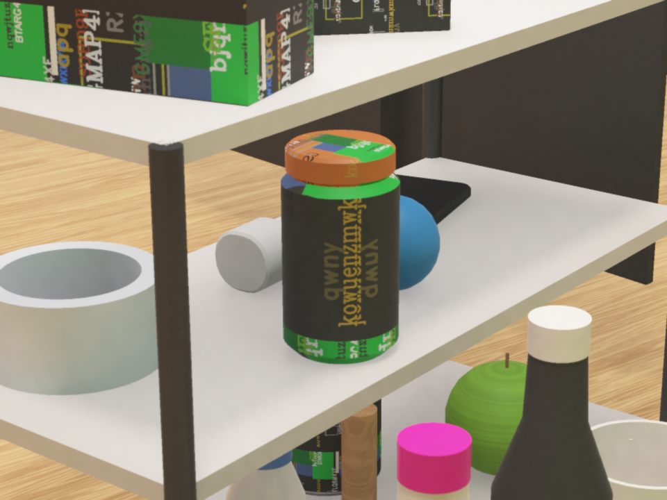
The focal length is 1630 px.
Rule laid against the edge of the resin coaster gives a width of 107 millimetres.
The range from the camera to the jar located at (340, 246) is 836 millimetres.
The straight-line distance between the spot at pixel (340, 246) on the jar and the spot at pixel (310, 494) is 279 millimetres.
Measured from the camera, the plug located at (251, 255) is 951 millimetres away.
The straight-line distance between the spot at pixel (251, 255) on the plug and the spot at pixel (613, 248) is 239 millimetres.
